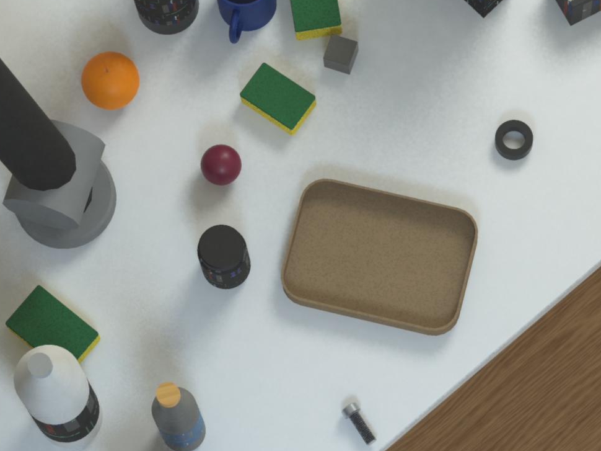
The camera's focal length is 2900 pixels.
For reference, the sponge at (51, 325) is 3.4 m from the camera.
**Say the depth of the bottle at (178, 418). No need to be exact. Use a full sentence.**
The range from the camera to the bottle at (178, 418) is 3.2 m.

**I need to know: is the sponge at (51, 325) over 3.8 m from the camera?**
no

